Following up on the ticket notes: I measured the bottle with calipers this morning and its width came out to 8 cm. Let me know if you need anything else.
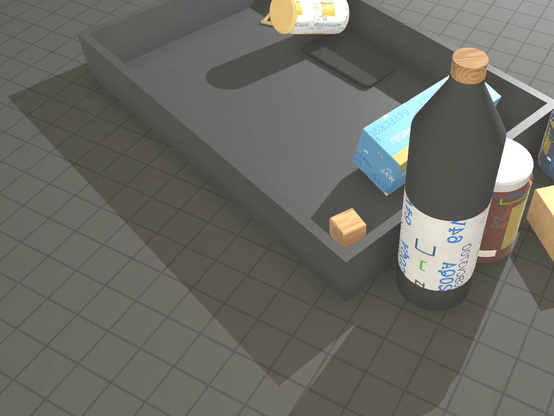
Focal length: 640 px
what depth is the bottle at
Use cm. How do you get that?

True size ≈ 8.0 cm (given)
Edges: (407, 168), (493, 189)
Size in pixels = √((493 - 407)² + (189 - 168)²) = 89 px
Distance from the camera = focal length · true size / size in pixels = 640 · 8.0 / 89 = 57.5 cm
